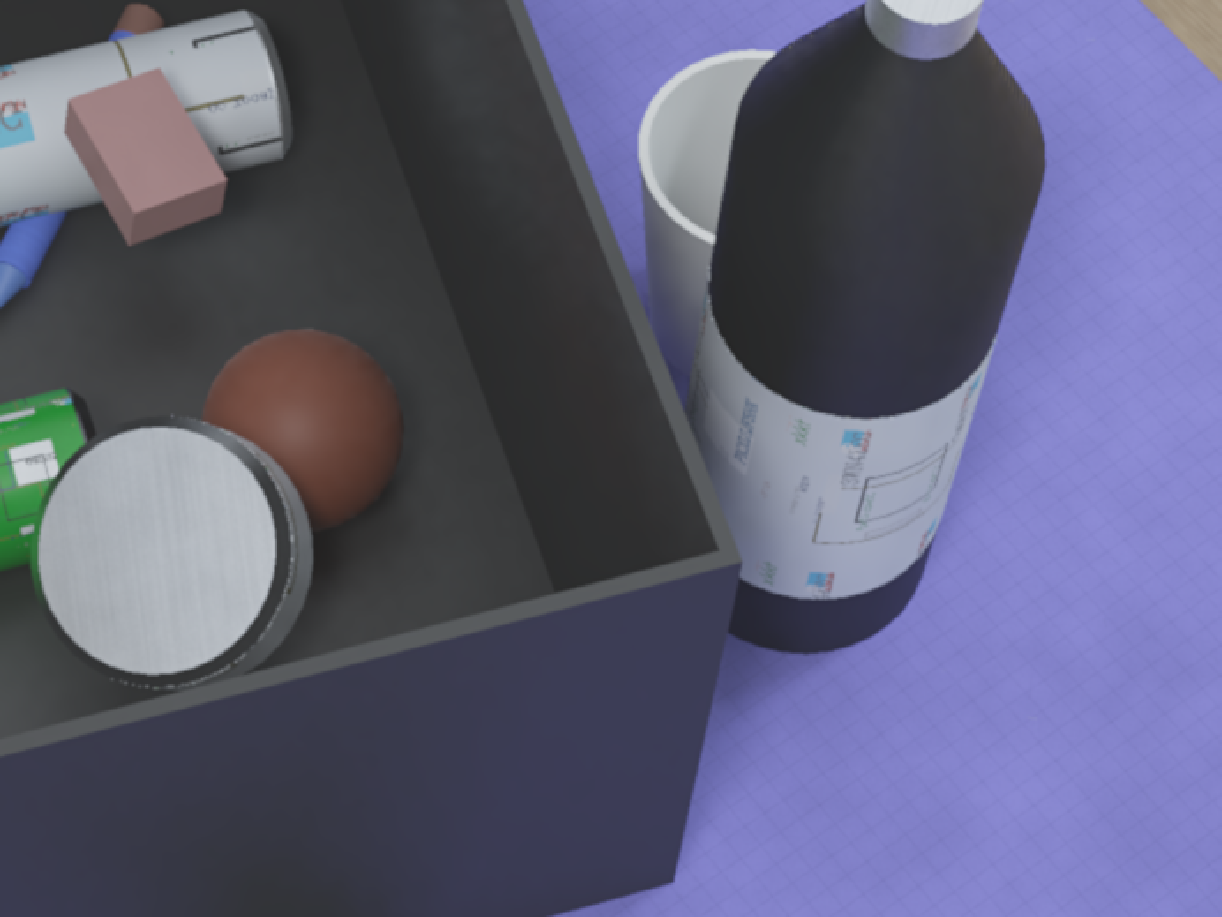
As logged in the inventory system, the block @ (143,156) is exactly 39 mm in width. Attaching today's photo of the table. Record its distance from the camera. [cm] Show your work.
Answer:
True size ≈ 3.9 cm (as stated)
Edge pixels: (94, 184), (193, 127)
Apparent size = √((193 - 94)² + (184 - 127)²) = 114 px
Focal length ≈ 3720 px
Distance from the camera = focal length × true size / apparent size = 3720 × 3.9 / 114 = 127.3 cm
